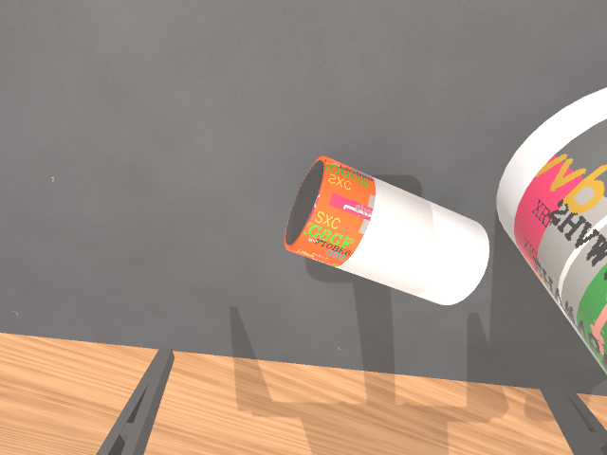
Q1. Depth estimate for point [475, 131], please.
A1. 118 millimetres.

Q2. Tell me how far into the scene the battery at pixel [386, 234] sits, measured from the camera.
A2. 106 millimetres.

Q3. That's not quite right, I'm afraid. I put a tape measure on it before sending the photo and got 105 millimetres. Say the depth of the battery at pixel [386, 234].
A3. 105 millimetres.

